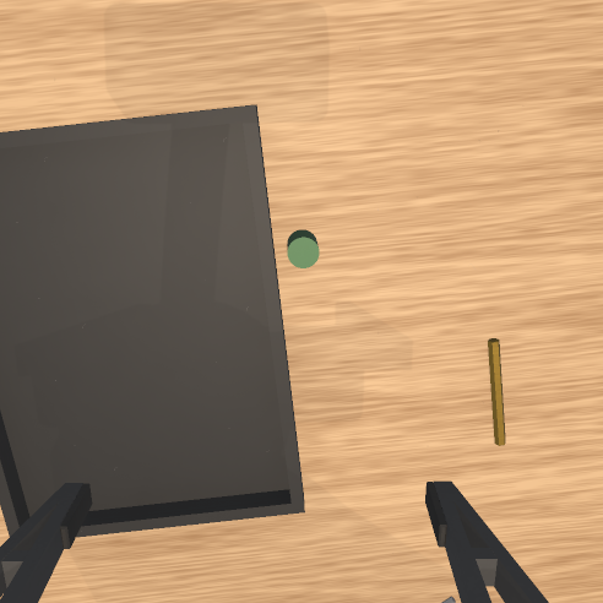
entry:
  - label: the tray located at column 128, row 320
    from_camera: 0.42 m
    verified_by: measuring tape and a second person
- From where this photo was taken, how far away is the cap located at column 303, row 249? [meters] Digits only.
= 0.388
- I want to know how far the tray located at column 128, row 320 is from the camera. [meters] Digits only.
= 0.42
